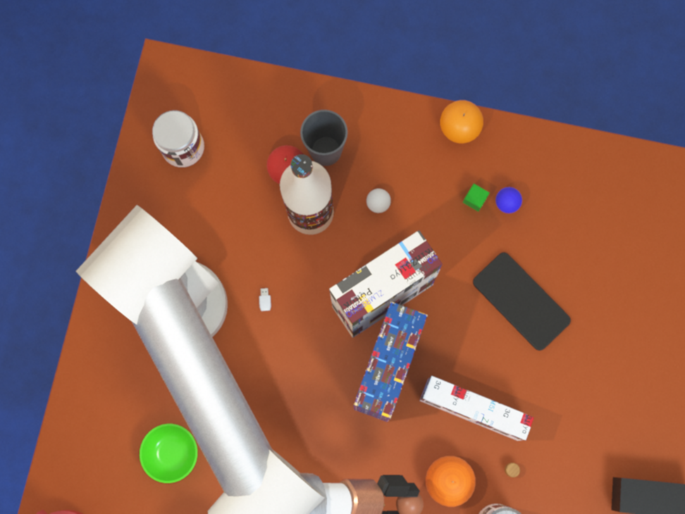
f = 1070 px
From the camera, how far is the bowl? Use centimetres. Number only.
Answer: 170
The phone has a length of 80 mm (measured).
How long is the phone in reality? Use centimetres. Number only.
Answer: 8
